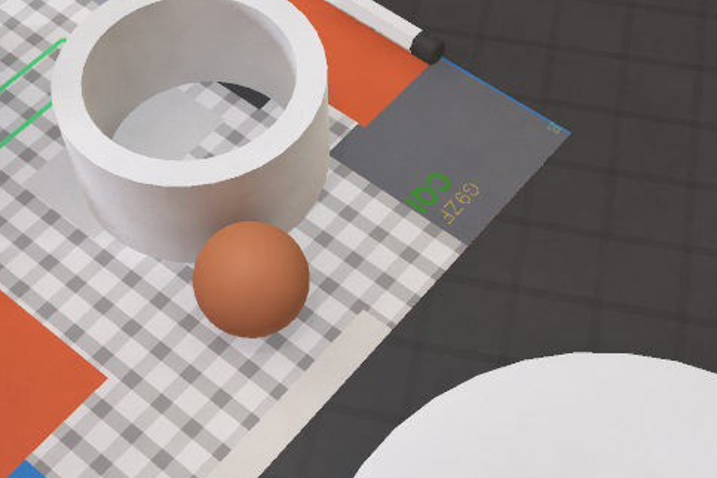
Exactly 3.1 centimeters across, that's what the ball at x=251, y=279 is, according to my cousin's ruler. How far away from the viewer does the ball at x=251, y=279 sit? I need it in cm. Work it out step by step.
Actual span ≈ 3.1 cm (from the question)
Edges: (199, 254), (302, 305)
Apparent span = √((302 - 199)² + (305 - 254)²) = 115 px
Focal length ≈ 1160 px
Depth = focal length · actual span / apparent span = 1160 · 3.1 / 115 = 31.3 cm
